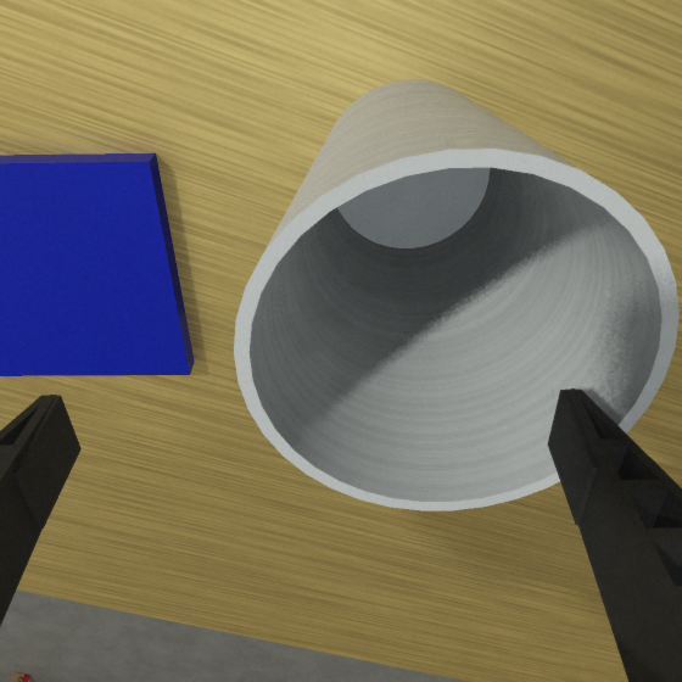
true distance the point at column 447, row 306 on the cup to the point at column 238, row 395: 11.1 cm
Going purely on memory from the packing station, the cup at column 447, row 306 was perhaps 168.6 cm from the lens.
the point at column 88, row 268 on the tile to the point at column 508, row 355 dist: 14.9 cm
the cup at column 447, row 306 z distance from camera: 19.5 cm
